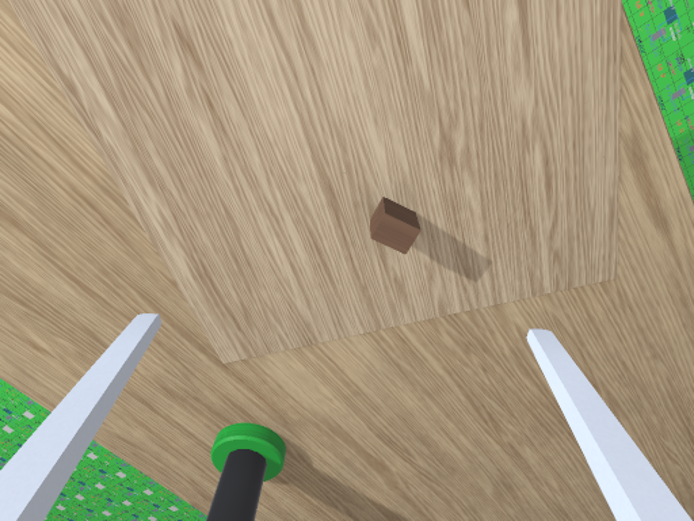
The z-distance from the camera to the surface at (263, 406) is 468 mm.
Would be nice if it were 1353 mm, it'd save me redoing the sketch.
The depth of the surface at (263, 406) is 468 mm.
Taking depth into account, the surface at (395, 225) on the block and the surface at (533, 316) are 187 mm apart.
